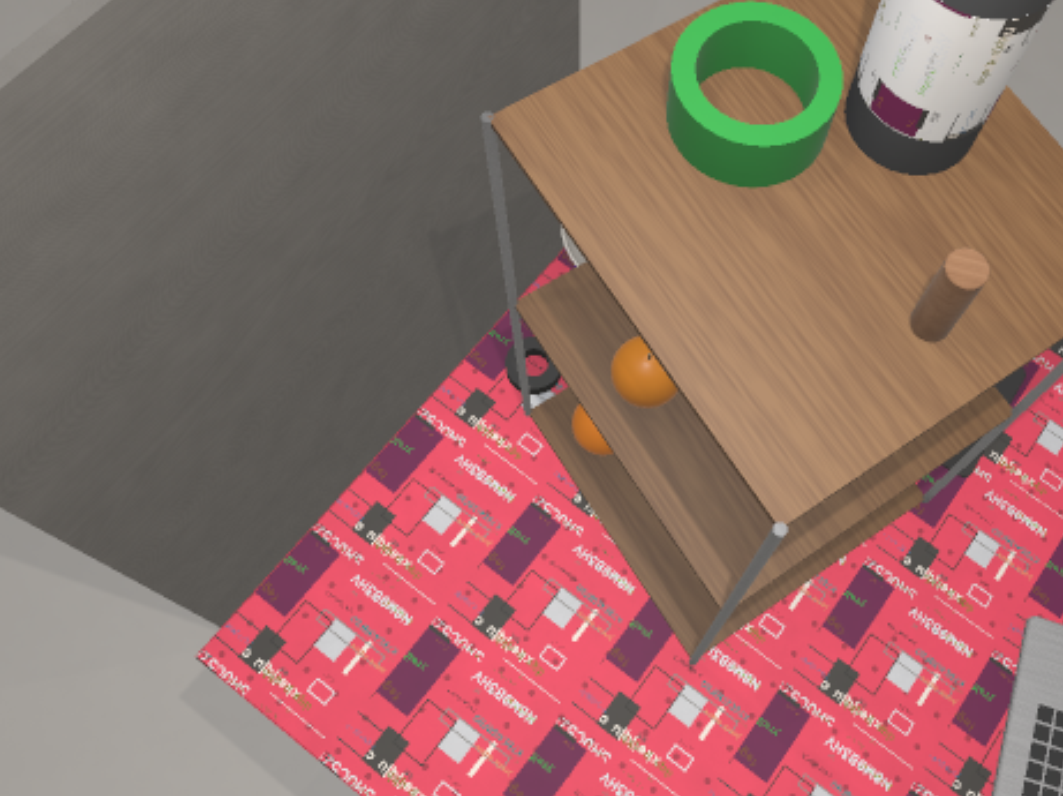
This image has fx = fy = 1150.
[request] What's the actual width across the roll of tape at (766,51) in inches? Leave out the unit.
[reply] 3.9
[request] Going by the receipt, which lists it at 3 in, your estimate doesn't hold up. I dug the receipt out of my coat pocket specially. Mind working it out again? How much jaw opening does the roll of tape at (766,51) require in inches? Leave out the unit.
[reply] 3
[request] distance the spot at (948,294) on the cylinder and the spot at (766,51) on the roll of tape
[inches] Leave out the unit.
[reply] 6.4
